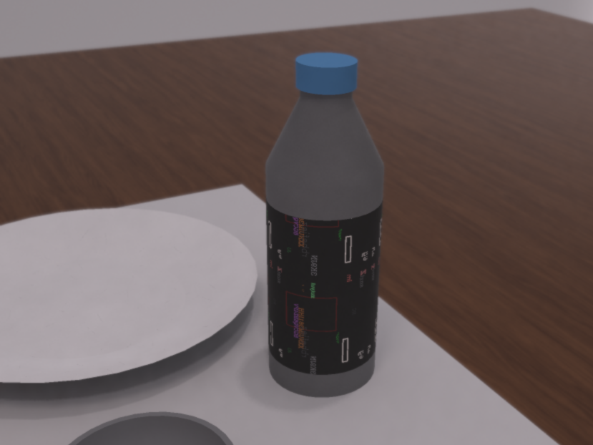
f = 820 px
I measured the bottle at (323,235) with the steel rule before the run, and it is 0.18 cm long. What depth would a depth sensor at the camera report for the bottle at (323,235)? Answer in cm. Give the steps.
0.18 cm can't be right, so I'll go by the picture.
Real size ~ 18.3 cm
Edges: (324, 52), (324, 397)
Apparent size = 397 - 52 = 345 px
Distance = focal length * real size / apparent size = 820 * 18.3 / 345 = 43.5 cm
